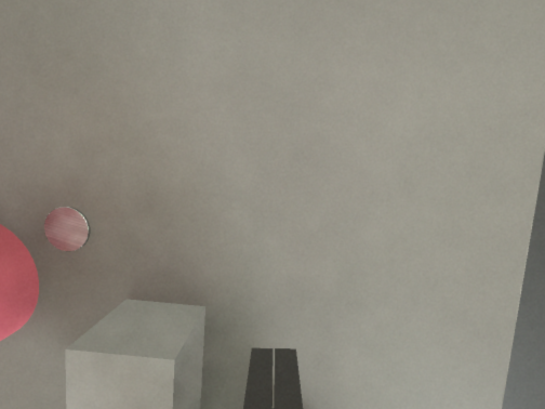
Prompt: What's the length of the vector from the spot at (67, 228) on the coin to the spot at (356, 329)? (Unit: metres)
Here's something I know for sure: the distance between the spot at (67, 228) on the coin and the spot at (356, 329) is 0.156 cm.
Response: About 0.156 m, going by the photo. Is 0.156 cm a typo?

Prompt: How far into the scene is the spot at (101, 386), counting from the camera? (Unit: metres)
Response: around 0.134 m

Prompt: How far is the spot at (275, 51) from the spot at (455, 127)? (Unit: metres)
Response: around 0.091 m

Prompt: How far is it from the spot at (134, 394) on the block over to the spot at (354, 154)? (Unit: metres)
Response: around 0.139 m

